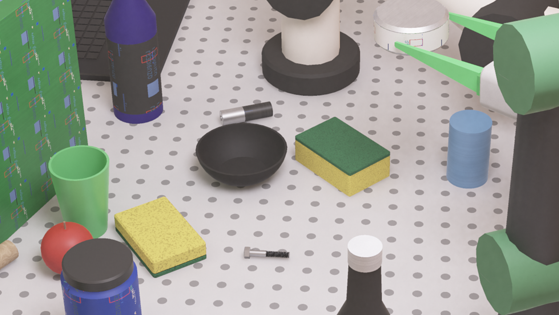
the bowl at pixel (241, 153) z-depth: 6.1ft
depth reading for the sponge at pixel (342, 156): 5.9ft
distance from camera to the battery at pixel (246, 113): 6.3ft
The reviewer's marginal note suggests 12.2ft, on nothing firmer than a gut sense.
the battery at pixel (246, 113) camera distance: 6.3ft
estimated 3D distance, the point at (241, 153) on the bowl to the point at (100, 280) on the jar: 1.4ft
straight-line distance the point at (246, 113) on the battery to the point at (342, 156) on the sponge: 0.6ft
